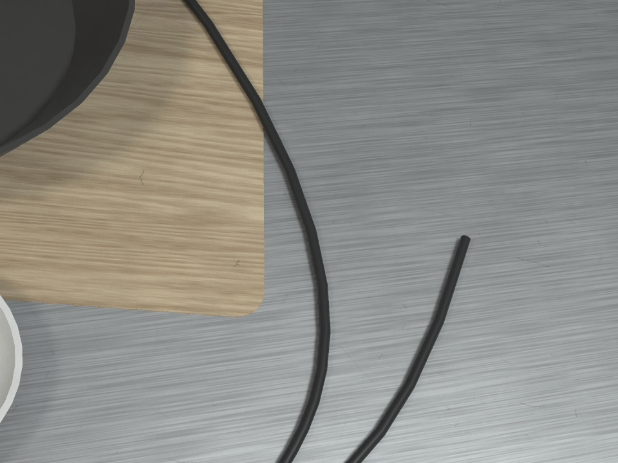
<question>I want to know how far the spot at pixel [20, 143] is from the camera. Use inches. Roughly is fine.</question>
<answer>23</answer>
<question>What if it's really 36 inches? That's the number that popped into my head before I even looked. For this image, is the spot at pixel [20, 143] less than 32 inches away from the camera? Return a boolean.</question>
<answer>True</answer>
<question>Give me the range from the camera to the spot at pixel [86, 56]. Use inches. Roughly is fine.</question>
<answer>25</answer>
